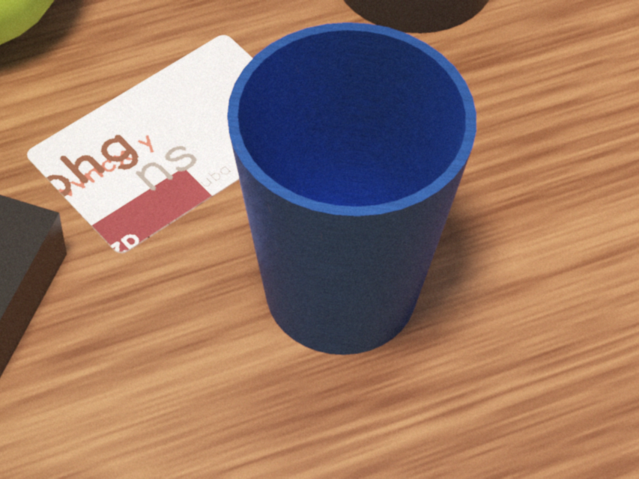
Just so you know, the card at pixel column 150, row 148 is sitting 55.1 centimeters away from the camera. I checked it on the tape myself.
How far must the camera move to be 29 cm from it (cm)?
26.1 cm
